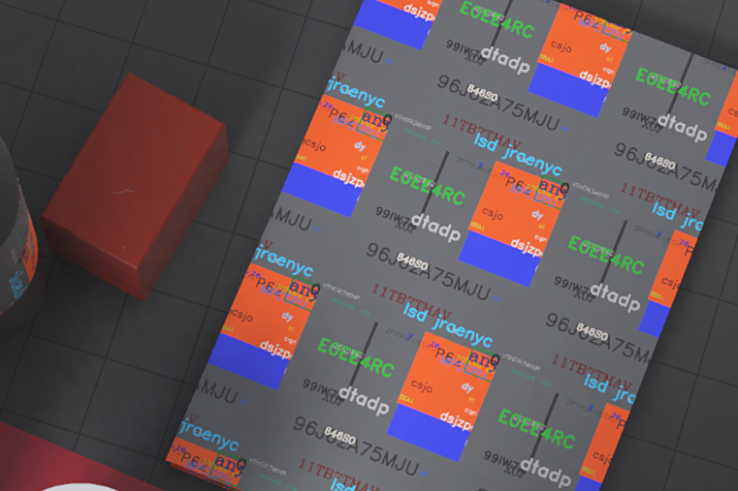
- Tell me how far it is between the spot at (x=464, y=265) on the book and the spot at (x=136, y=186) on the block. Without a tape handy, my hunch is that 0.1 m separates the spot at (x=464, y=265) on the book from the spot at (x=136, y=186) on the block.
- 0.14 m
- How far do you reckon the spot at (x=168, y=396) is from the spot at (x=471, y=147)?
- 0.16 m
